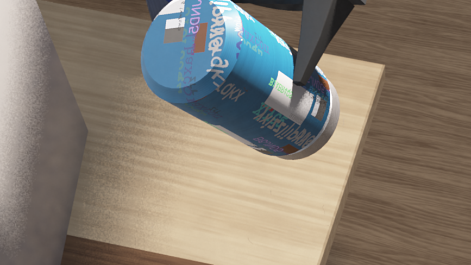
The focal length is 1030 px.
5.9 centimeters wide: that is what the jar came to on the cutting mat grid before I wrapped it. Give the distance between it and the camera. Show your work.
Real size = 5.9 cm (your figure)
Endpoints: (208, 124), (275, 35)
Apparent size = √((275 - 208)² + (124 - 35)²) = 111 px
Depth = focal length × real size / apparent size = 1030 × 5.9 / 111 = 54.7 cm
